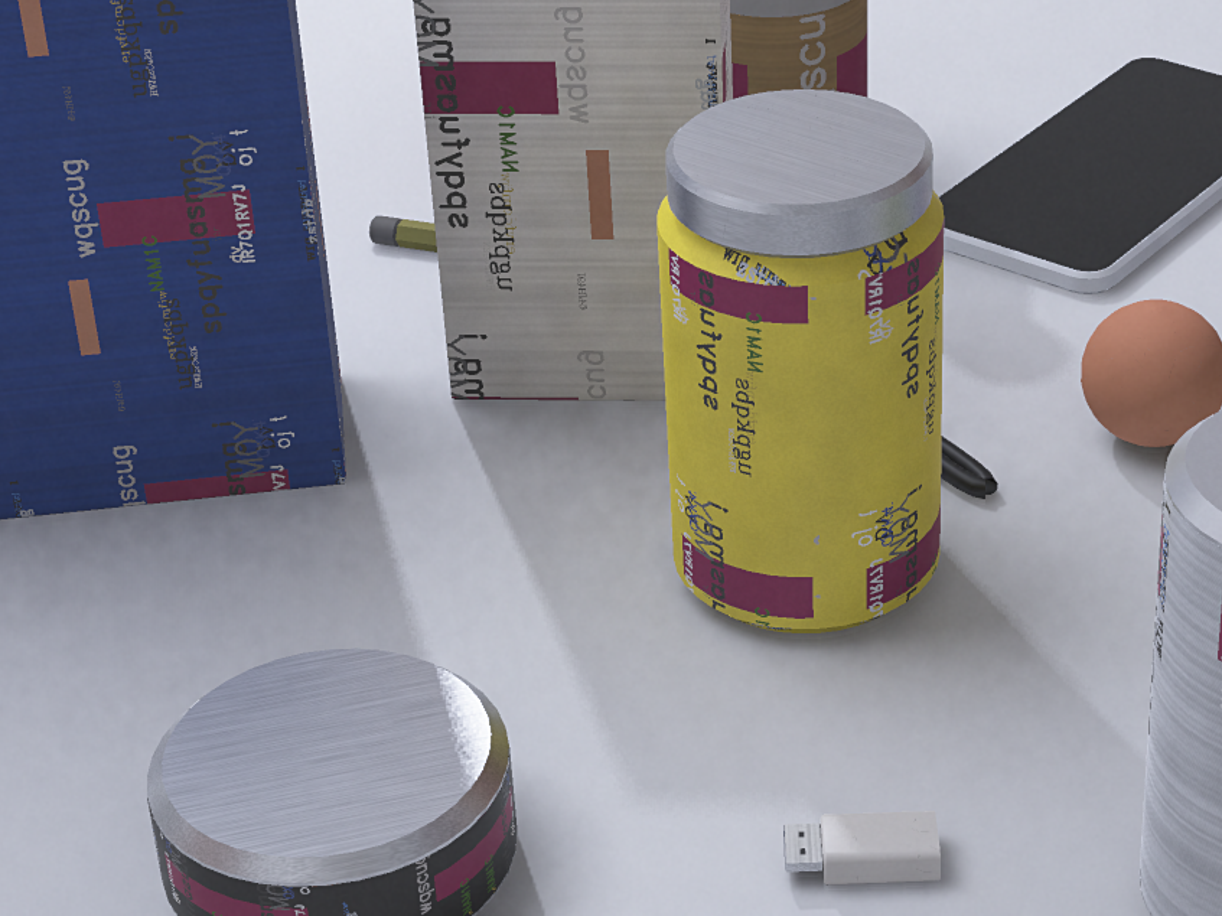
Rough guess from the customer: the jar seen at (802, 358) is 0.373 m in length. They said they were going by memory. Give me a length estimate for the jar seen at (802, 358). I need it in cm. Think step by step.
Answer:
Distance from the camera ~ 73.7 cm
Endpoints: (799, 90), (799, 632)
Span in the image = 632 - 90 = 542 px
Focal length ~ 2820 px
Actual span = distance from the camera * span in the image / focal length = 73.7 * 542 / 2820 = 14.2 cm
